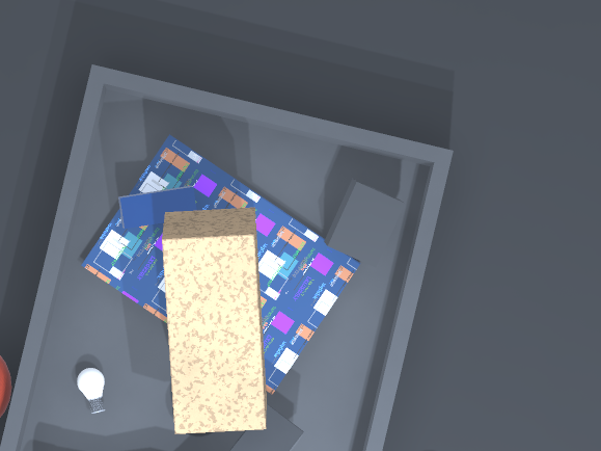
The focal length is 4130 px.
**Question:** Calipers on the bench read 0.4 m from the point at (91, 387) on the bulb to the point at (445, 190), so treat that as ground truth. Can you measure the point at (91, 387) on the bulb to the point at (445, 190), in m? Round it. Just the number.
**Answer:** 0.4

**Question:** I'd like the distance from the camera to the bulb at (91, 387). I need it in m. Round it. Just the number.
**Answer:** 4

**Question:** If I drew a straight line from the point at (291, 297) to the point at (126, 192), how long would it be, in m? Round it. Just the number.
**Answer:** 0.2

